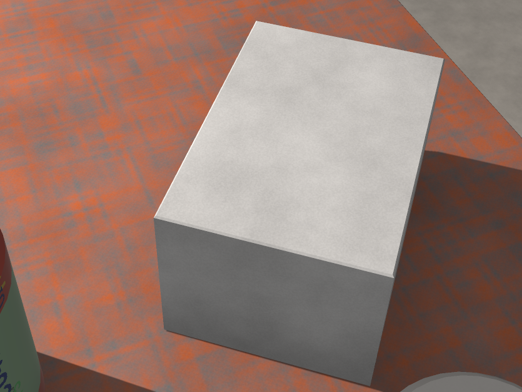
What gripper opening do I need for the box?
10 cm
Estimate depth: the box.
34 cm
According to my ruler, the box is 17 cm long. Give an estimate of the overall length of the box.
17 cm
